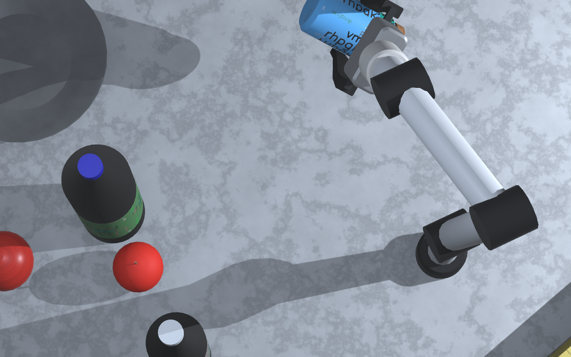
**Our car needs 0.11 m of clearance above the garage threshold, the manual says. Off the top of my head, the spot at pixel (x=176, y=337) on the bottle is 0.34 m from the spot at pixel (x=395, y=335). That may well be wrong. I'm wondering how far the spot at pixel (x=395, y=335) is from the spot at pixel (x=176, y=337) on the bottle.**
0.41 m or so.

